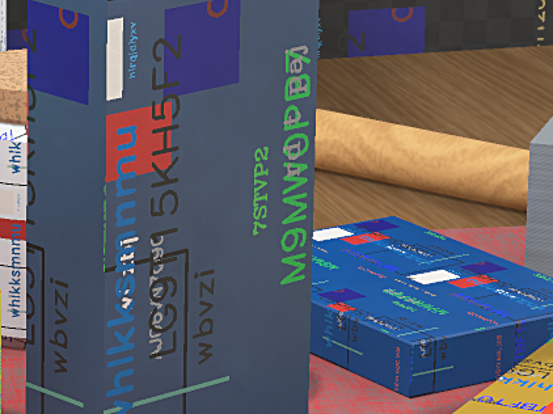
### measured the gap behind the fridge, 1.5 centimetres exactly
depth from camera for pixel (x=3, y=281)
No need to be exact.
~140 centimetres

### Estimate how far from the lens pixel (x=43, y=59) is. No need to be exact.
~120 centimetres

